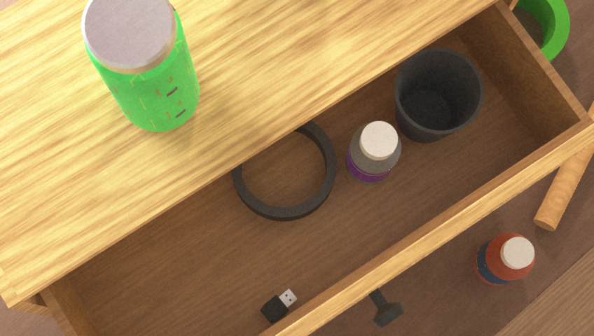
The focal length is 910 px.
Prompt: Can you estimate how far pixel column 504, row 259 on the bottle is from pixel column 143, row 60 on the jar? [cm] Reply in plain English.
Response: About 47.6 centimetres apart.

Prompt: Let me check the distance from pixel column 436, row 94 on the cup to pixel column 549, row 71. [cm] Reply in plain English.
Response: Close to 12.9 centimetres.

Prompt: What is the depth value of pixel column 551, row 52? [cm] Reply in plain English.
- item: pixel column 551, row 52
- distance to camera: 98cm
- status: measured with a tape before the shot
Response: You said it's 98 centimetres.

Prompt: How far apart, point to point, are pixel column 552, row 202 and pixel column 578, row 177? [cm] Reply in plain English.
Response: 4.2 centimetres

